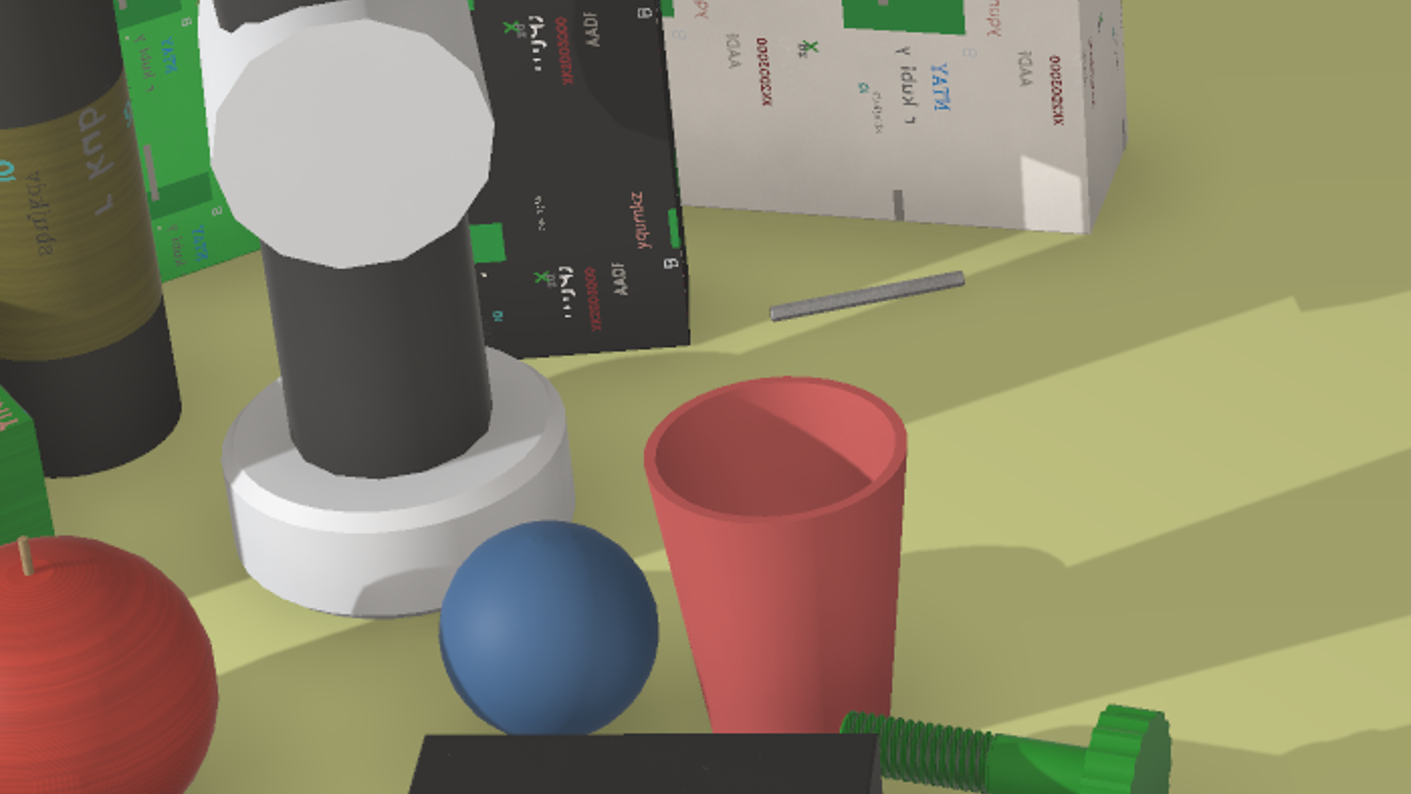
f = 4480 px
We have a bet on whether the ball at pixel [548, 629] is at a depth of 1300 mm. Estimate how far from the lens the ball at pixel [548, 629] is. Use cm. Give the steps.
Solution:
True size ≈ 5.5 cm
Edges: (441, 626), (657, 626)
Apparent size = 657 - 441 = 216 px
Depth = focal length · true size / apparent size = 4480 · 5.5 / 216 = 114.1 cm
